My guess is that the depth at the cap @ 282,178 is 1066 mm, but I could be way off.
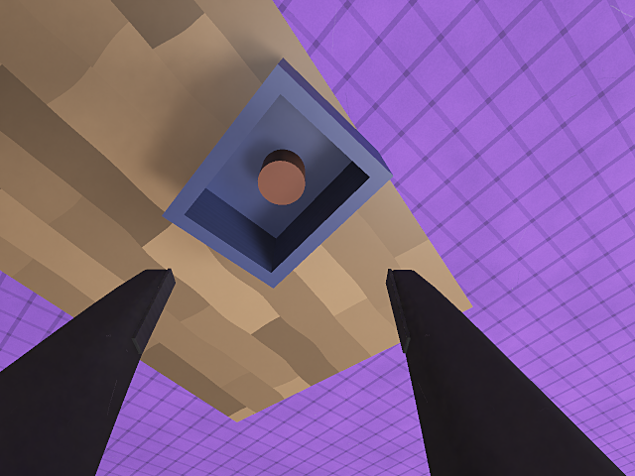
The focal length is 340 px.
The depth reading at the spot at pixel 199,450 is 355 mm.
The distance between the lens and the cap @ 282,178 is 176 mm.
